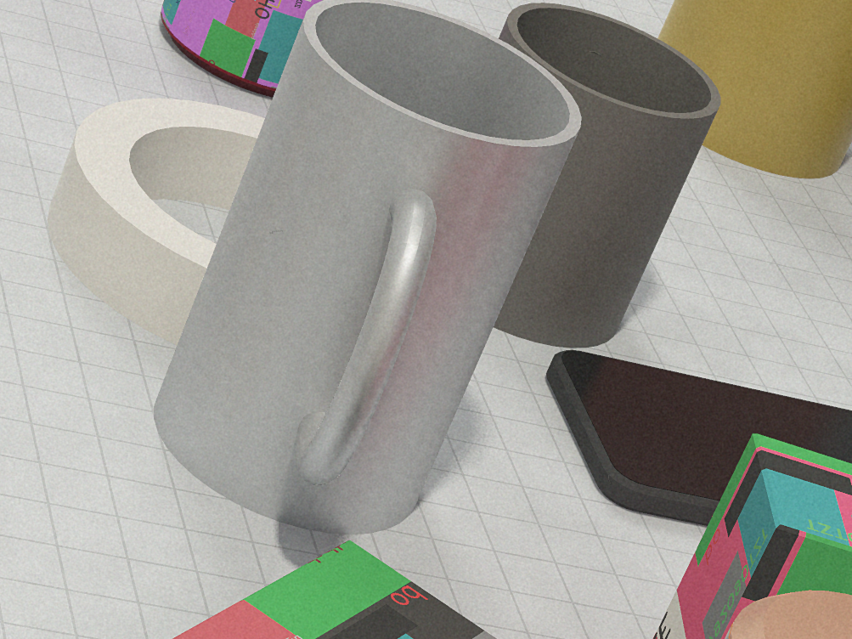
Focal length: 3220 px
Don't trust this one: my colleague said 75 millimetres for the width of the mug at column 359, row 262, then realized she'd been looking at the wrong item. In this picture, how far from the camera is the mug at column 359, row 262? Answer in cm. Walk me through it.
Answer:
Physical span ≈ 6.9 cm
Opposite edges: (226, 215), (495, 320)
Span in the image = √((495 − 226)² + (320 − 215)²) = 289 px
Depth = focal length × physical span ÷ span in the image = 3220 × 6.9 ÷ 289 = 76.9 cm
